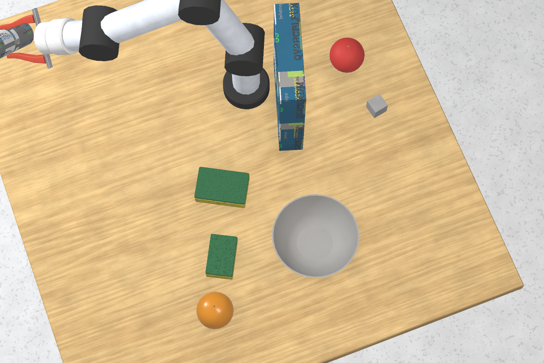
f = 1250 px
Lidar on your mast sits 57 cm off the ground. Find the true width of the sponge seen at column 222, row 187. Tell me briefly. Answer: Something like 7 cm.
